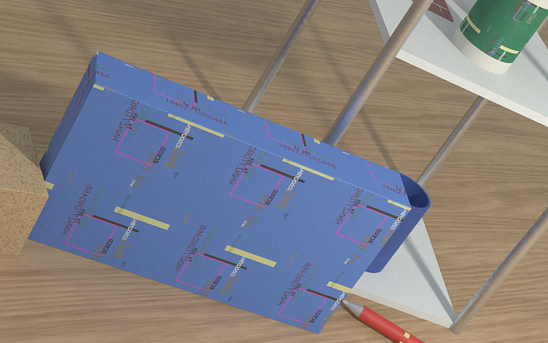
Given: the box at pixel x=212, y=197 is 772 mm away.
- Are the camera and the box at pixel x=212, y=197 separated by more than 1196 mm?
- no
